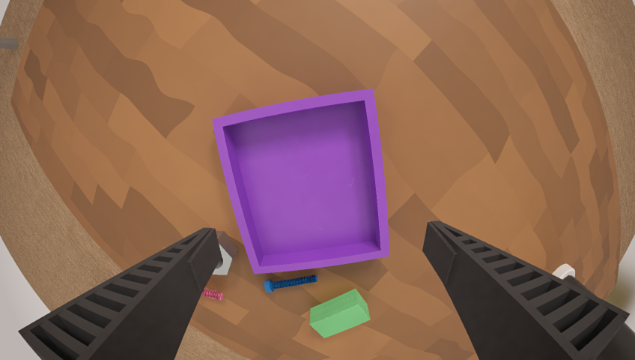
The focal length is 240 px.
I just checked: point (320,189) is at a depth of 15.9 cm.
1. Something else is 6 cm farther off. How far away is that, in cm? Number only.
21.9
